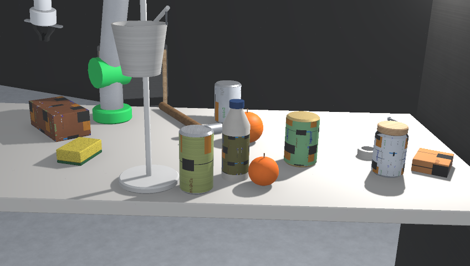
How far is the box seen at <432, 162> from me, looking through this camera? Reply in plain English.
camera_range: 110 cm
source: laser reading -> Seen from the camera, the box seen at <432, 162> lies at a depth of 110 cm.
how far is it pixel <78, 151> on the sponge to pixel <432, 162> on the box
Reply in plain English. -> In the real scene, pixel <78, 151> on the sponge and pixel <432, 162> on the box are separated by 78.9 cm, point to point.
